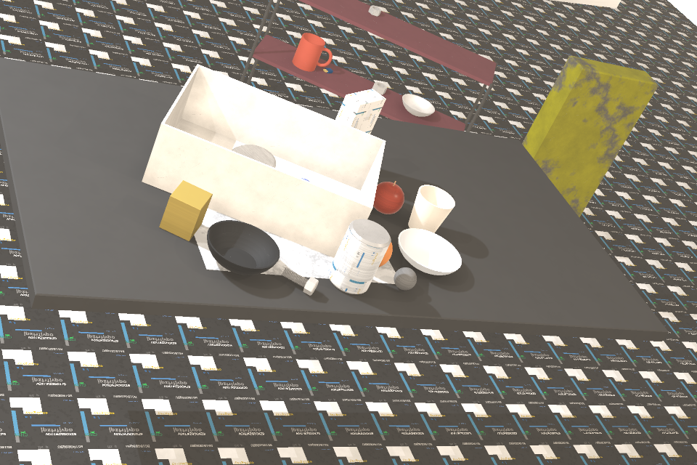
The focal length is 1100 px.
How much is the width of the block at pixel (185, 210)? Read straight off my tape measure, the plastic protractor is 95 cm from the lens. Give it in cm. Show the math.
Depth ≈ 177.5 cm
Edge pixels: (168, 202), (202, 218)
Span in the image = √((202 − 168)² + (218 − 202)²) = 38 px
Physical span = depth × span in the image ÷ focal length = 177.5 × 38 ÷ 1100 = 6.1 cm
